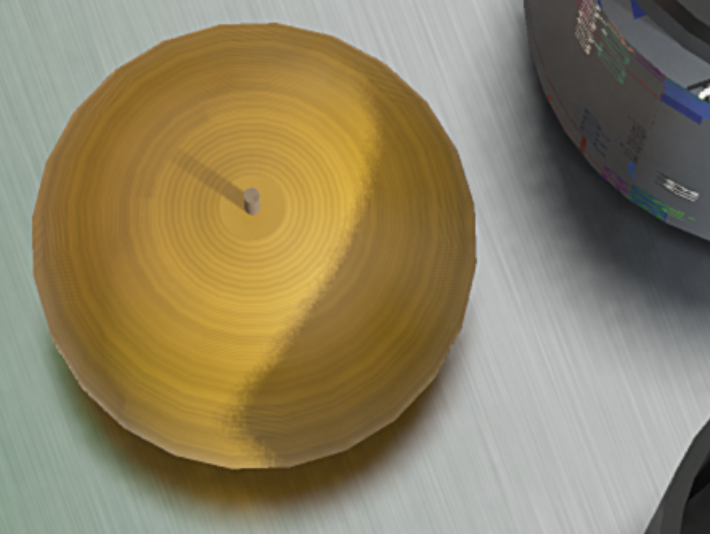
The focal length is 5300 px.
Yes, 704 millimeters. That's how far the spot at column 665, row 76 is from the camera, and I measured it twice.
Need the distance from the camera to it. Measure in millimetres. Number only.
704

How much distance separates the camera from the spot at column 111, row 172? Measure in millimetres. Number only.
741

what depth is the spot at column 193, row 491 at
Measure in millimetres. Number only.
787

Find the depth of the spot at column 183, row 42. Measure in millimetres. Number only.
754

